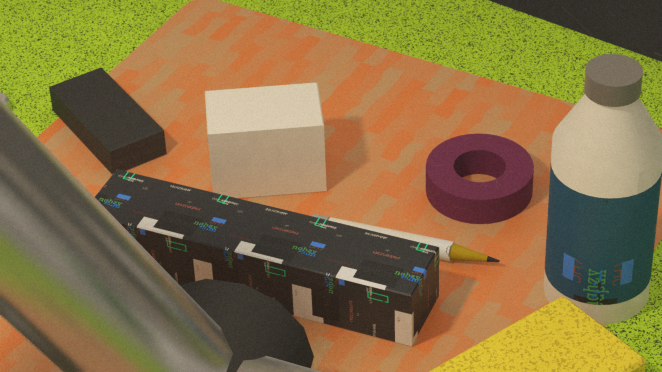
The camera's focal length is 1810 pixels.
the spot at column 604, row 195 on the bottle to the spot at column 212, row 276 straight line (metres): 0.232
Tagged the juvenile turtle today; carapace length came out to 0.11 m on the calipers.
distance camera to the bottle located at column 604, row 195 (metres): 0.962
